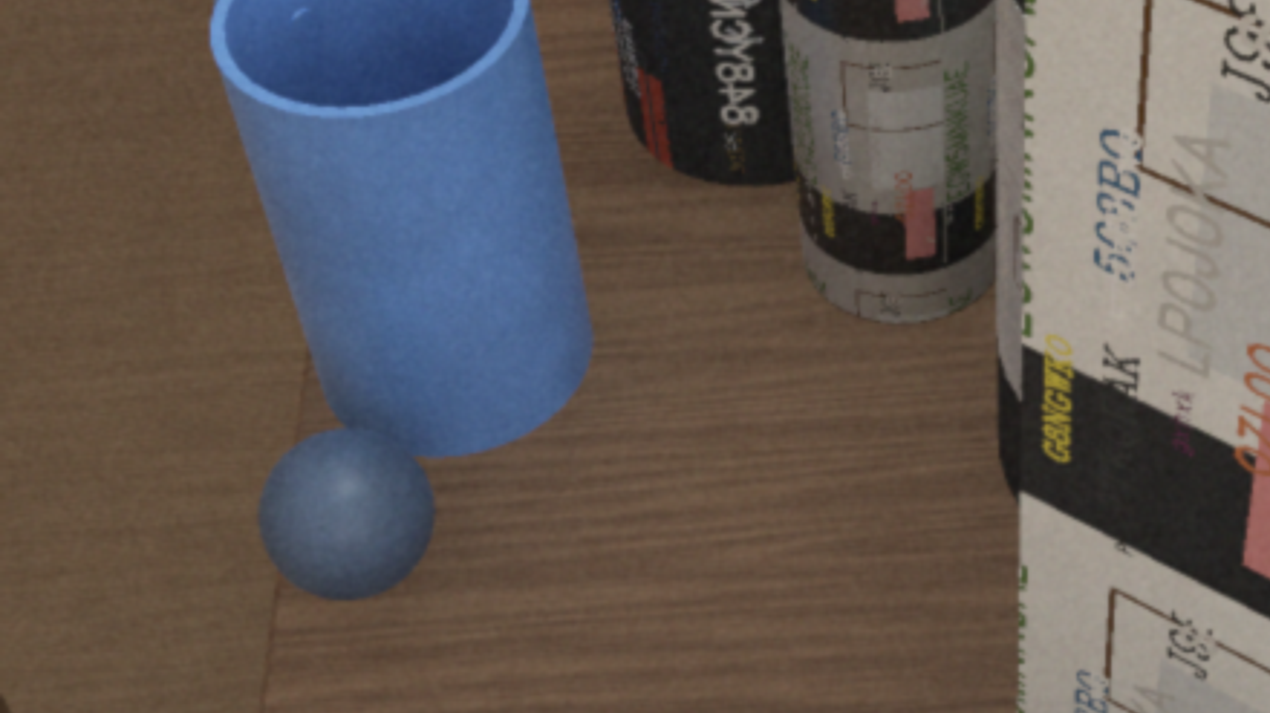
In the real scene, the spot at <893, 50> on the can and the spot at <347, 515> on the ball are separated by 16.1 cm, point to point.
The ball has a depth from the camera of 52.9 cm.
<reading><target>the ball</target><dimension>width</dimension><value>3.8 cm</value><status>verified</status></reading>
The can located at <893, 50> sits 53.4 cm from the camera.
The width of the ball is 3.8 cm.
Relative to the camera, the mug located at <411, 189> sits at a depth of 51.5 cm.
